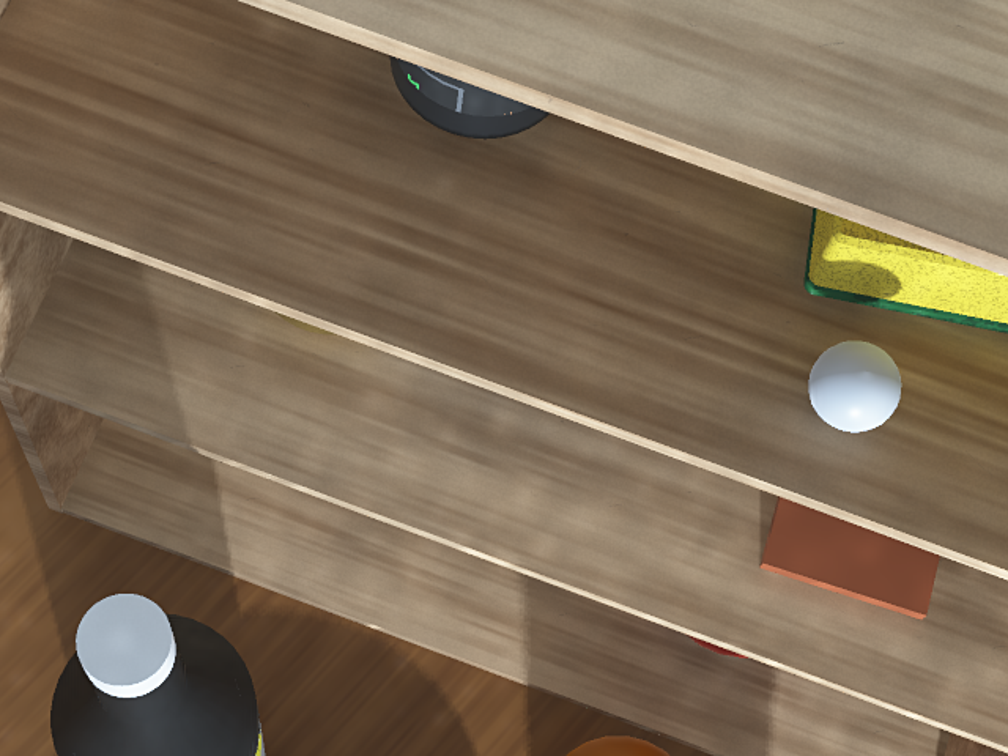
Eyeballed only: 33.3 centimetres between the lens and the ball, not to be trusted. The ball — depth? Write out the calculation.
Physical size ≈ 2.7 cm
Endpoints: (808, 385), (900, 385)
Size in the image = 900 - 808 = 92 px
Focal length ≈ 1900 px
Depth = focal length × physical size / size in the image = 1900 × 2.7 / 92 = 55.8 cm
